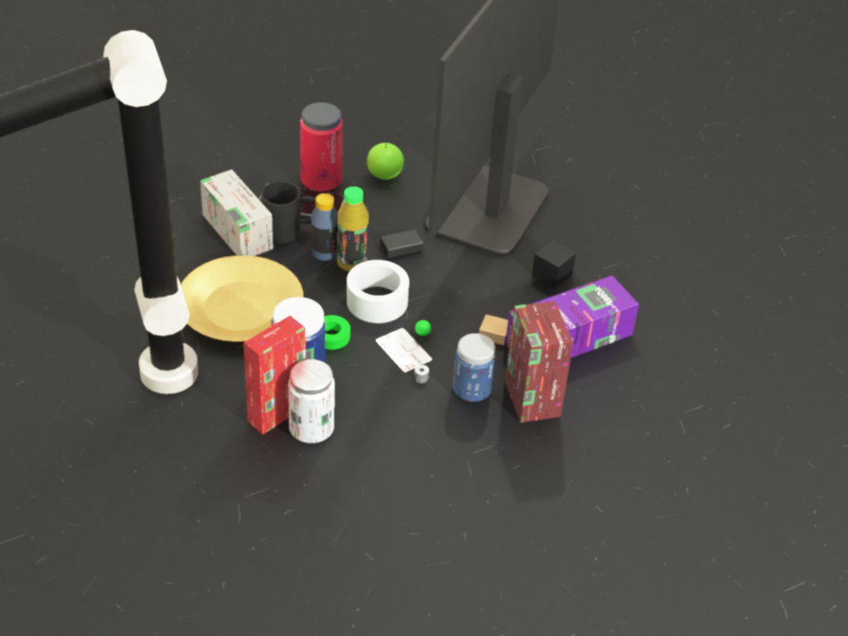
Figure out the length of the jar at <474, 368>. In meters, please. 0.11 m
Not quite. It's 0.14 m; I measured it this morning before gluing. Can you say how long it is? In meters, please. 0.14 m
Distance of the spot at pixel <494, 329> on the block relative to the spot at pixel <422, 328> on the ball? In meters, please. 0.15 m
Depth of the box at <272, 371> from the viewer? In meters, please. 2.72 m
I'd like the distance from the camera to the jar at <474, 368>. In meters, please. 2.83 m
